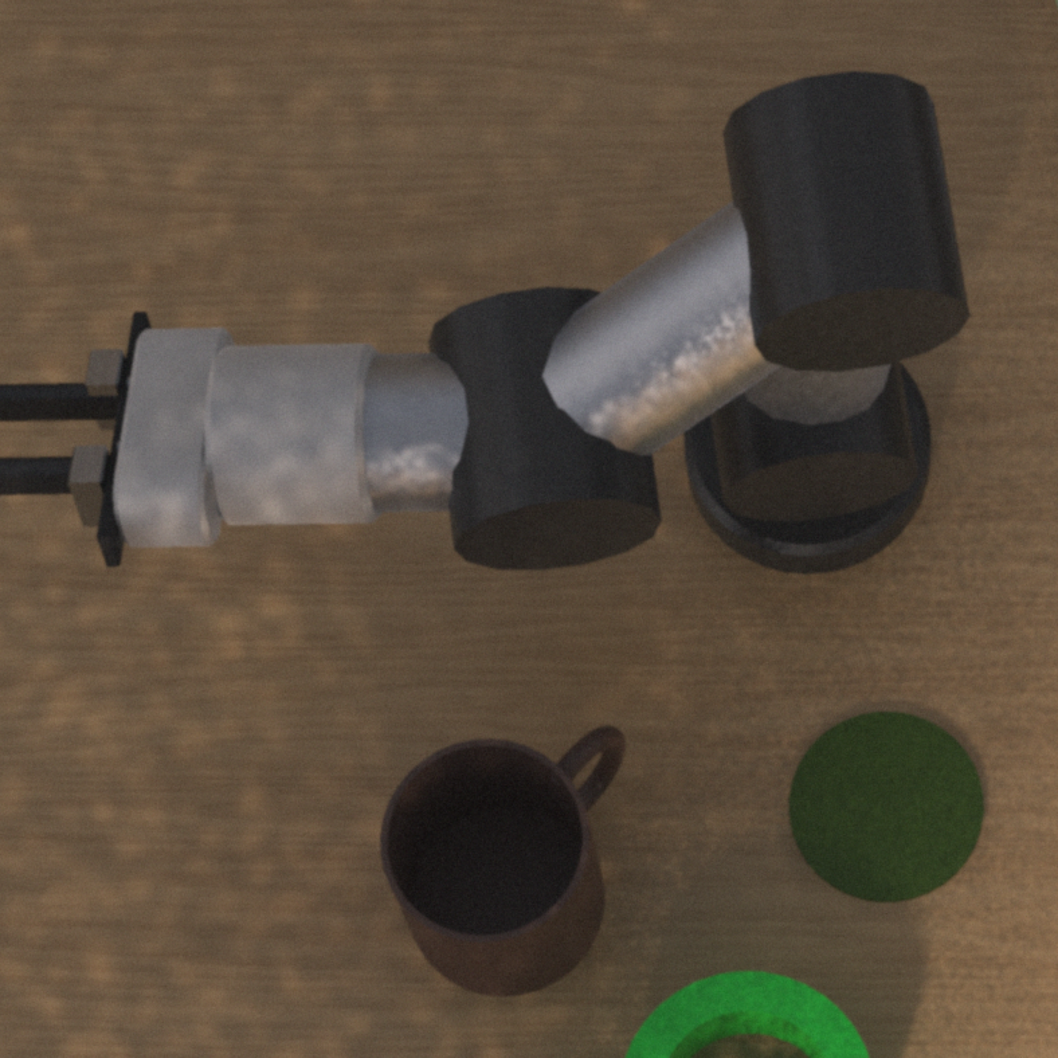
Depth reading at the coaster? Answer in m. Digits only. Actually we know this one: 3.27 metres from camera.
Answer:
3.27
